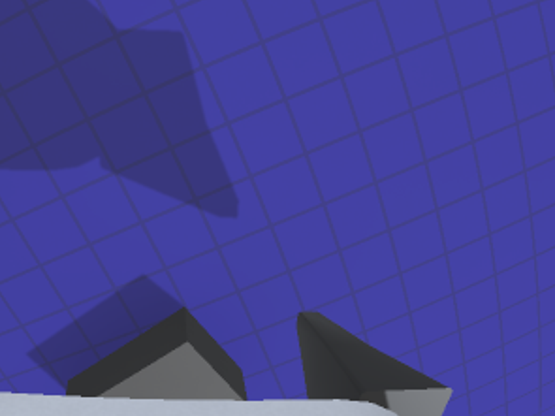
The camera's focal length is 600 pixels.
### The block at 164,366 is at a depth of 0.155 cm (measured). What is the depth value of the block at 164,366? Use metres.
It looks closer to 0.155m, so I'd double-check that 0.155 cm.

